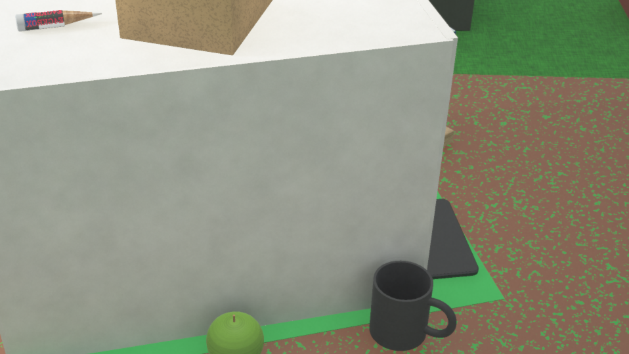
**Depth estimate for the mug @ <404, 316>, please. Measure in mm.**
1054

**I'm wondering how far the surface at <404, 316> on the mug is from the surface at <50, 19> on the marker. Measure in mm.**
520

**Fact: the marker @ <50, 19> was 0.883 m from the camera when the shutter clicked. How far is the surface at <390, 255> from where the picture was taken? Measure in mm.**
1042

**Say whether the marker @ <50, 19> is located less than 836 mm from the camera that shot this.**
Nope.

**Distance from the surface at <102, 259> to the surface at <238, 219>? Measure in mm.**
150

